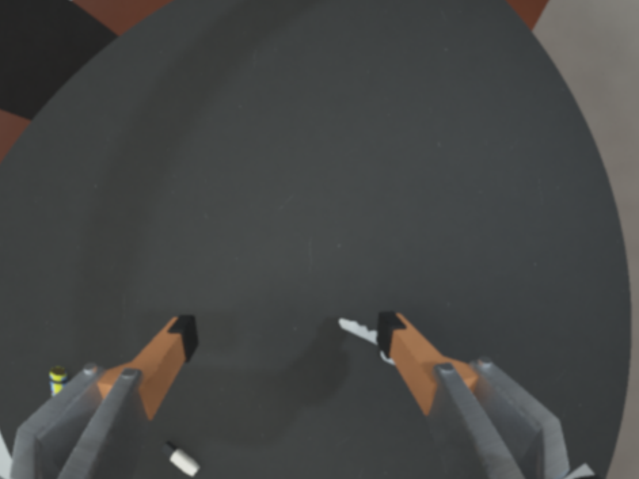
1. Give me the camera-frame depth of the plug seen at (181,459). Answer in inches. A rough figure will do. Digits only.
6
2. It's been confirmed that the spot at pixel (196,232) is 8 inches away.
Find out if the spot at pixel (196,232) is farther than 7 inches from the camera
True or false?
True
